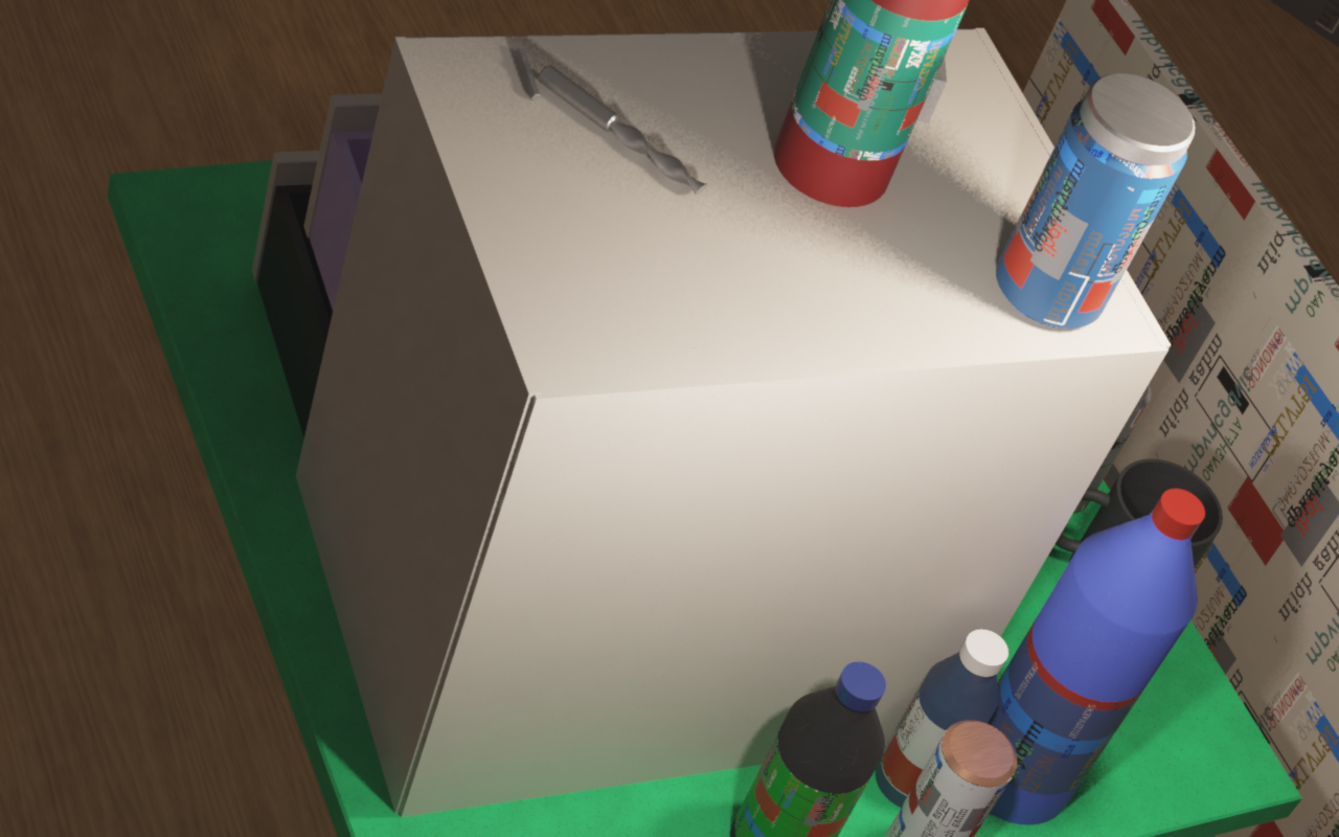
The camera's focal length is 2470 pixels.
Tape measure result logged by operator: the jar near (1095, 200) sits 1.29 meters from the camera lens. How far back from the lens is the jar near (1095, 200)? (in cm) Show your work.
Distance from the camera = 129.0 cm (given)
No estimate is needed, so the answer is 129.0 cm.
